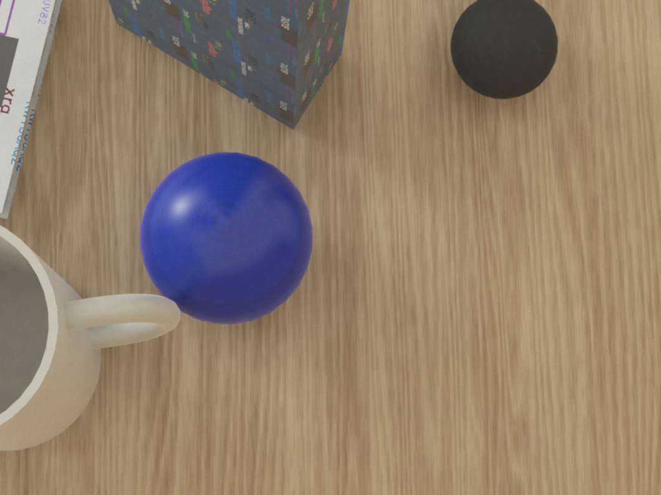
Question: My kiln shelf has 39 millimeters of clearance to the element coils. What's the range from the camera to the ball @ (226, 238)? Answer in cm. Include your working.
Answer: Physical size ≈ 6.5 cm
Edges: (140, 238), (312, 238)
Apparent size = 312 − 140 = 172 px
Focal length ≈ 1390 px
Distance from the camera = focal length × physical size ÷ apparent size = 1390 × 6.5 ÷ 172 = 52.5 cm
